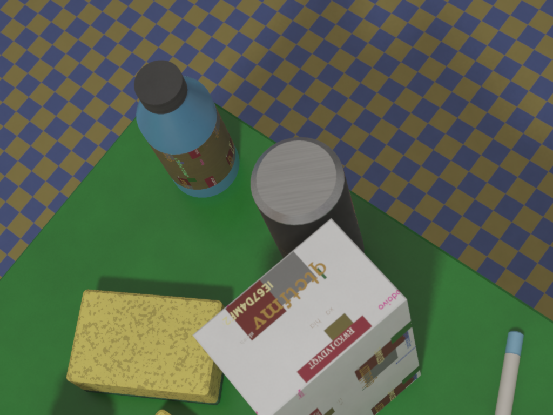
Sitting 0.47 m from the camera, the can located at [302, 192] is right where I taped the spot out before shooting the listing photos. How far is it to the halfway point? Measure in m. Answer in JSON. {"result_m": 0.235}
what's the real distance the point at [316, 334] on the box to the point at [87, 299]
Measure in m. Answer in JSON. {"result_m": 0.18}
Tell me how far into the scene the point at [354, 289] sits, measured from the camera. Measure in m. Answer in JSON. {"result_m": 0.417}
